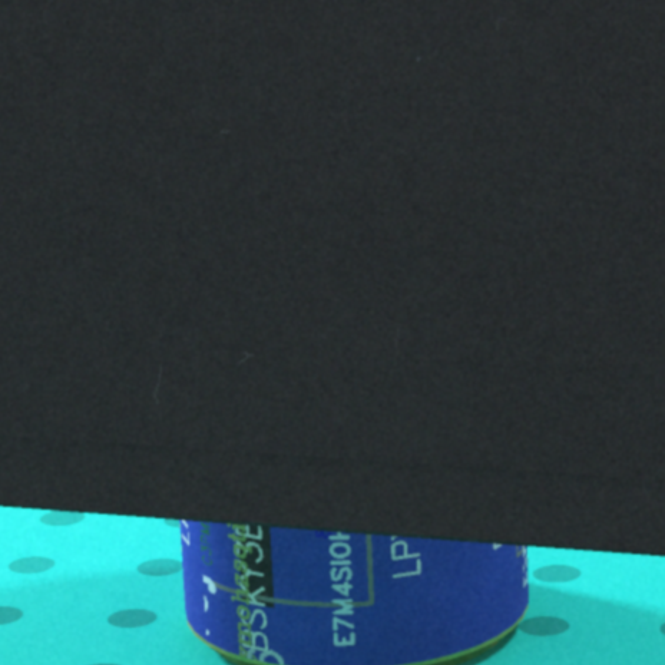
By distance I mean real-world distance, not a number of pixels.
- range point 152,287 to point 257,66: 0.037 m
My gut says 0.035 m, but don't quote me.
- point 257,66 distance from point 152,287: 0.037 m
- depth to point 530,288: 0.447 m
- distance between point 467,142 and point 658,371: 0.041 m
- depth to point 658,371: 0.445 m
